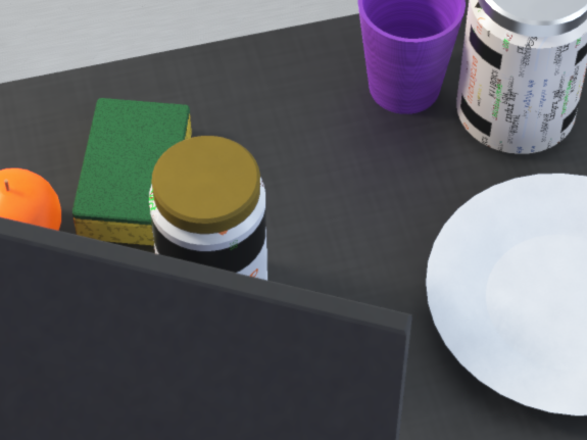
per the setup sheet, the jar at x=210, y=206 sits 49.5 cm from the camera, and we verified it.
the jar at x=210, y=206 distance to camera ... 49.5 cm
